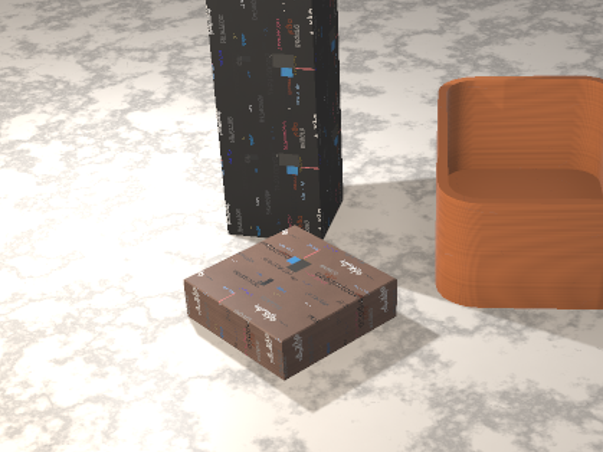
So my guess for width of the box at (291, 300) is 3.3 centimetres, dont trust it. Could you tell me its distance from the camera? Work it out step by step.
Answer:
Actual span: about 10.8 cm
Opposite edges: (220, 338), (357, 259)
Span in the image = sqrt((357 - 220)^2 + (338 - 259)^2) = 158 px
Focal length: about 1140 px
Depth = focal length * actual span / span in the image = 1140 * 10.8 / 158 = 77.9 cm
